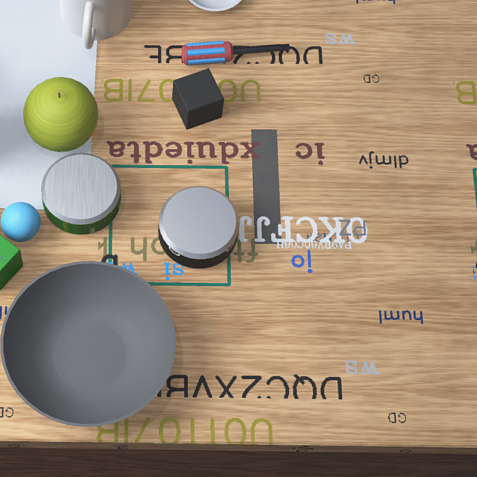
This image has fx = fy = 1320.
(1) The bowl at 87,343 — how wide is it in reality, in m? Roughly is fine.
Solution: 0.2 meters
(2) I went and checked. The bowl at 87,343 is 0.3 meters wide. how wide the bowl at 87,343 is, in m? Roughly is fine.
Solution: 0.3 meters
